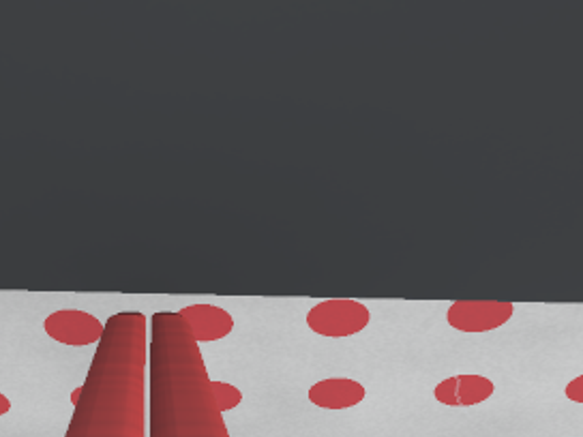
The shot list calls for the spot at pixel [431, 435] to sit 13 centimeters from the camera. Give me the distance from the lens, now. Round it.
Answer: Depth: 15 centimeters.
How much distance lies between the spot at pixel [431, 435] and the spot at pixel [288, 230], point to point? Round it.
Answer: Around 7 centimeters.
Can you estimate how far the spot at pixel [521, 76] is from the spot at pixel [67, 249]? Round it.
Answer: I get 6 centimeters.
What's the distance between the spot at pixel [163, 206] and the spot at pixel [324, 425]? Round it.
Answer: My estimate is 7 centimeters.
